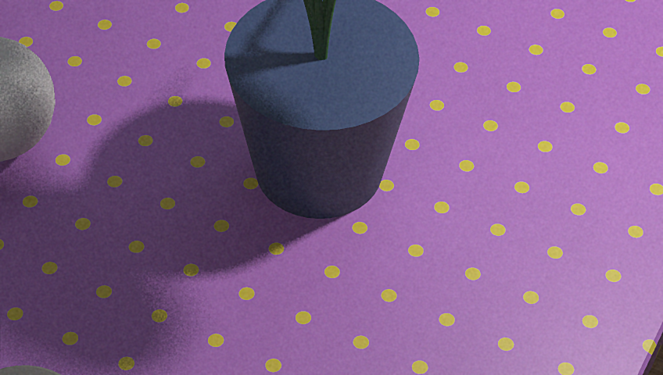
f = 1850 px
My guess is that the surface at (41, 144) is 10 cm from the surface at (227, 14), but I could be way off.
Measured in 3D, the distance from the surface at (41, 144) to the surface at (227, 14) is 14 cm.
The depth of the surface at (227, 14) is 107 cm.
